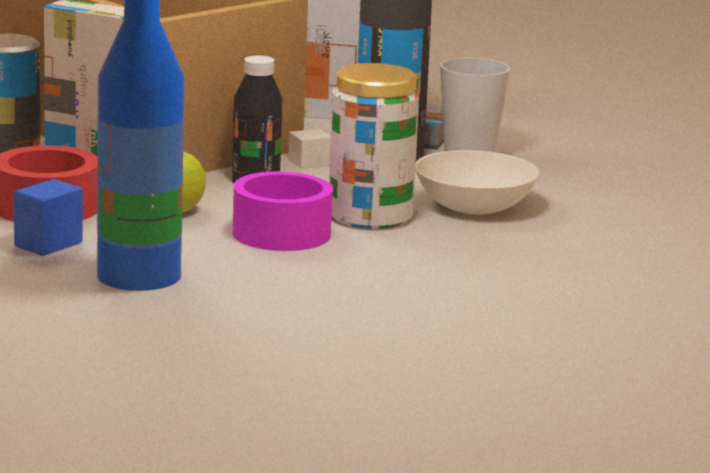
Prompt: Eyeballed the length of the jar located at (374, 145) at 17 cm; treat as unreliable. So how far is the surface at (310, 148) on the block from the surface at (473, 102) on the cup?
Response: Just about 18 cm.

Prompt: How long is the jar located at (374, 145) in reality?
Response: 16 cm or so.

